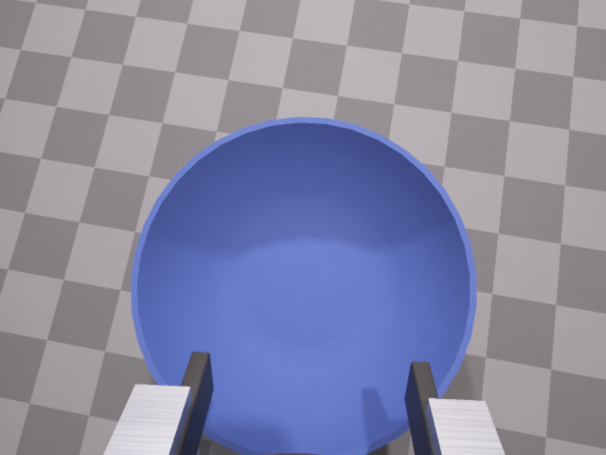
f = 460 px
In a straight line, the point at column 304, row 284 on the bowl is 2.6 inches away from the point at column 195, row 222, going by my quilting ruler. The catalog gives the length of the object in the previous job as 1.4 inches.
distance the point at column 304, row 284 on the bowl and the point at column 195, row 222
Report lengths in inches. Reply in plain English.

I get 2.6 inches.

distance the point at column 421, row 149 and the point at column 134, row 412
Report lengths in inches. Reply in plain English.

I get 7.9 inches.

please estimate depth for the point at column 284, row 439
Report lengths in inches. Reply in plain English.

That's 8 inches.

